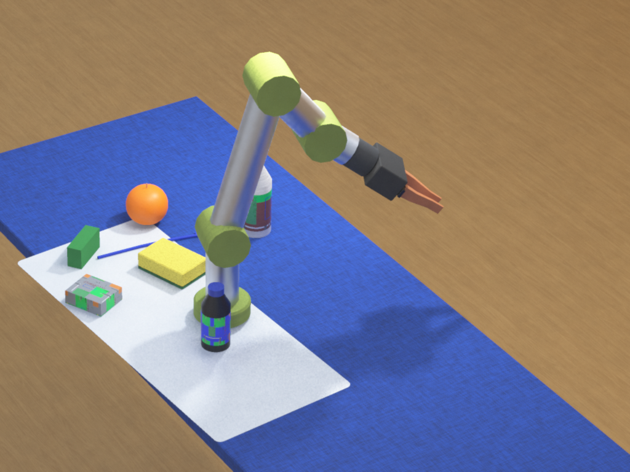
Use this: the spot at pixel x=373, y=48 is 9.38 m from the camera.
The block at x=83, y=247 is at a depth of 5.82 m.
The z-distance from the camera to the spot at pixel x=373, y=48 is 9.38 m.
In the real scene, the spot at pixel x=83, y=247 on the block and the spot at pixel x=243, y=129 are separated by 0.68 m, point to point.
